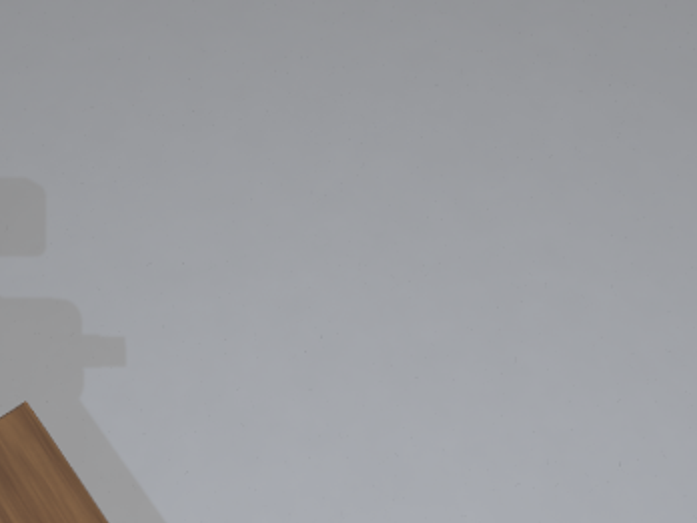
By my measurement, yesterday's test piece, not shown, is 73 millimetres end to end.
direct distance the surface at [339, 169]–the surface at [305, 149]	73 millimetres
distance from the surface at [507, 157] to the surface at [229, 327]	574 millimetres
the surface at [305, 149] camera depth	1499 millimetres
